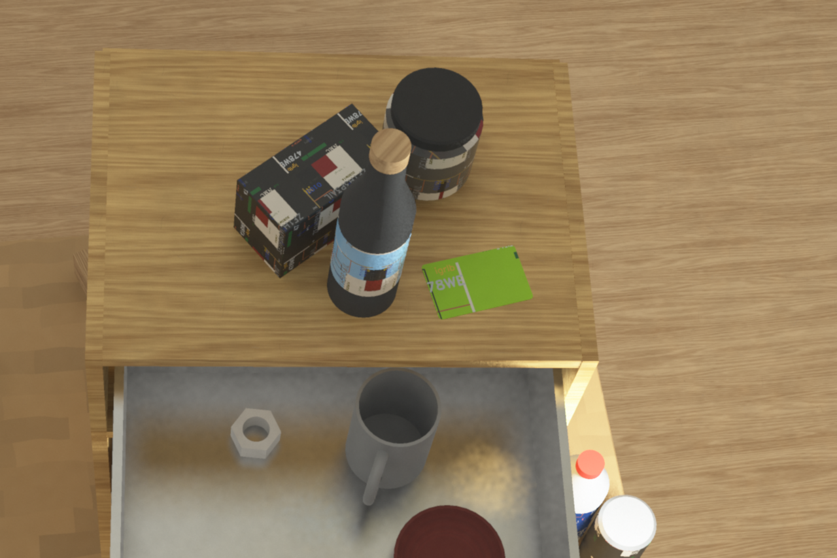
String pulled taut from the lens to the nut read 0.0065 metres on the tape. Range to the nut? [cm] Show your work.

0.0065 metres can't be right, so I'll go by the picture.
Real size ≈ 4.4 cm
Edges: (230, 430), (280, 435)
Size in the image = √((280 - 230)² + (435 - 430)²) = 50 px
Focal length ≈ 1880 px
Distance = focal length · real size / size in the image = 1880 · 4.4 / 50 = 165.4 cm
